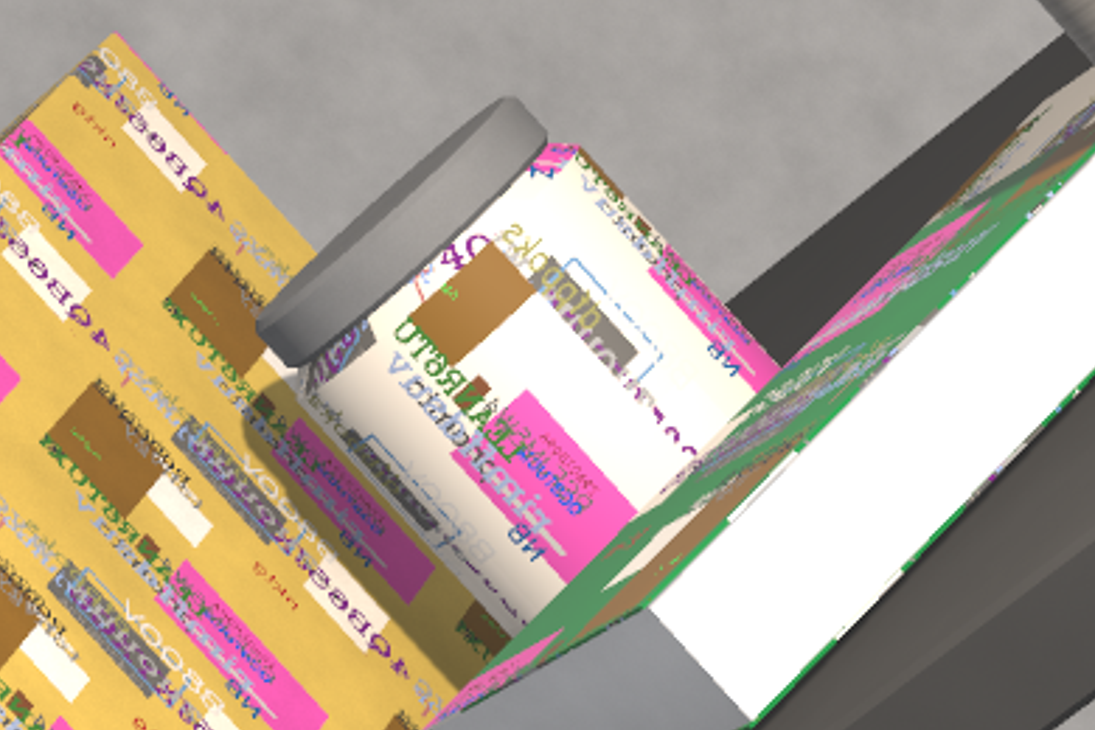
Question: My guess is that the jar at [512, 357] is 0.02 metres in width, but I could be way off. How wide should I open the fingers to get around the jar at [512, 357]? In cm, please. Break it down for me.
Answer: Depth ≈ 202.6 cm
Endpoints: (374, 482), (653, 229)
Size in the image = √((653 − 374)² + (482 − 229)²) = 377 px
Focal length ≈ 8740 px
True size = depth × size in the image ÷ focal length = 202.6 × 377 ÷ 8740 = 8.7 cm
